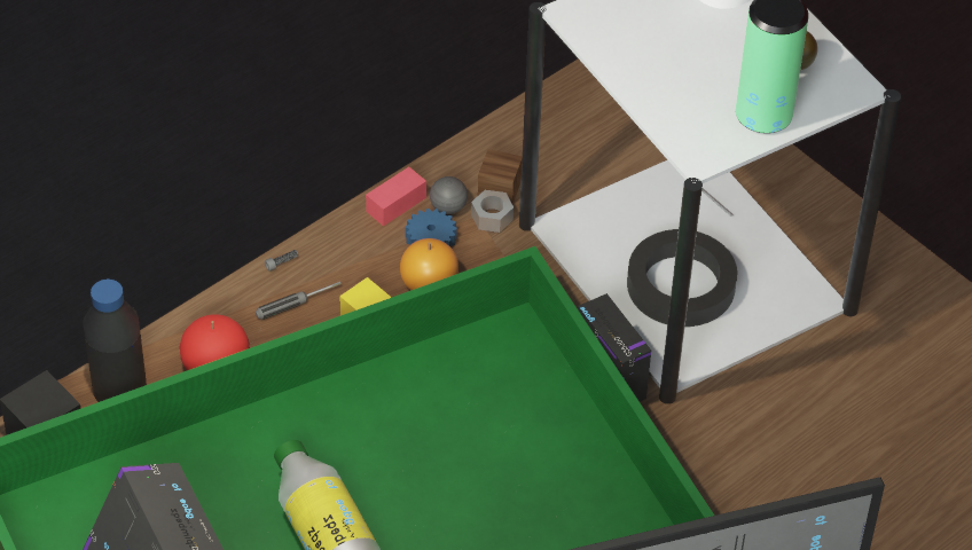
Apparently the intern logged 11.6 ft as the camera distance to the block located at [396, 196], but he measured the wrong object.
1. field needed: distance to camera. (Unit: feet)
Around 9 ft.
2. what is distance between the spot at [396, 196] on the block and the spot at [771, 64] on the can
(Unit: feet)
roughly 1.8 ft
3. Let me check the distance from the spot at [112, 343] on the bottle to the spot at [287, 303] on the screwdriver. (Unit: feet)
roughly 0.7 ft
